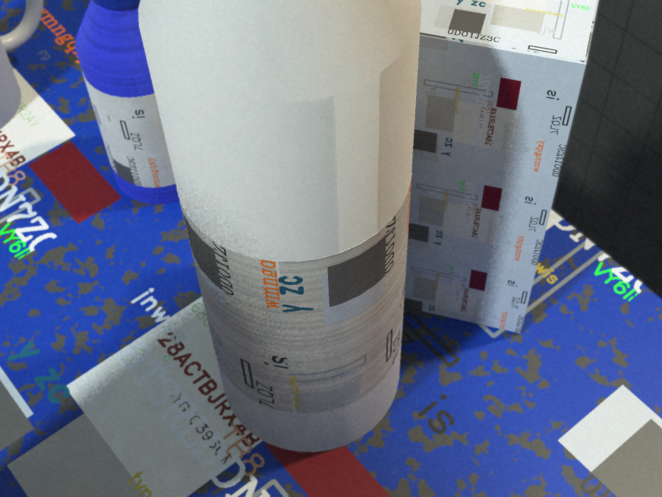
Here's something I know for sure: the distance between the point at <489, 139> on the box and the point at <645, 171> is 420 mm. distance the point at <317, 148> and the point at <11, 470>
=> 224 mm
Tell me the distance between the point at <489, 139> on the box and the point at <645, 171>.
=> 420 mm
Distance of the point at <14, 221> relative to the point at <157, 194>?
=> 71 mm
